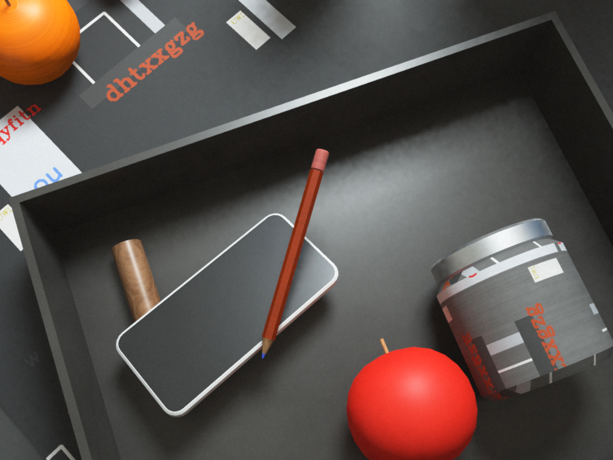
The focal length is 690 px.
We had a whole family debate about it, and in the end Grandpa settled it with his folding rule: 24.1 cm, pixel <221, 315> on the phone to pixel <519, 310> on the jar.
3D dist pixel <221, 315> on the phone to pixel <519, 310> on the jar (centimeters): 24.1
